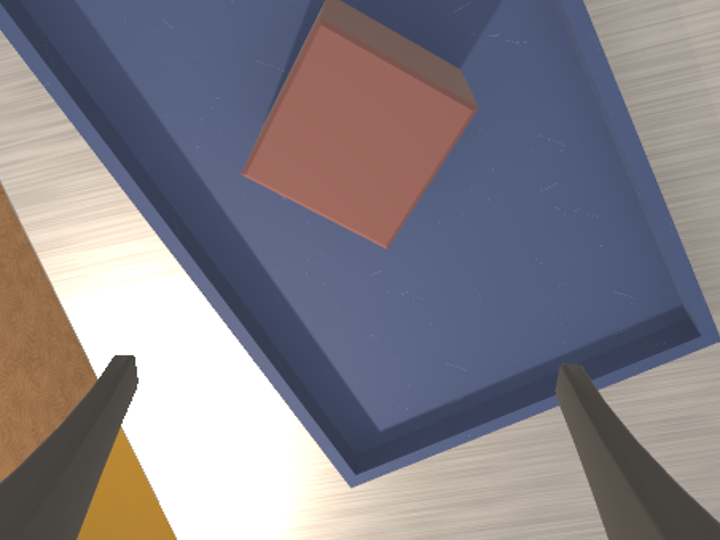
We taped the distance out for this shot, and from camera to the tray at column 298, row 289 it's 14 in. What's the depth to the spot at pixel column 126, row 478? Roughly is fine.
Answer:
58 in.
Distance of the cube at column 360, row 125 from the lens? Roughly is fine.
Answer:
10 in.
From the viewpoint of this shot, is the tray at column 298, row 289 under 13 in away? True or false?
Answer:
False.
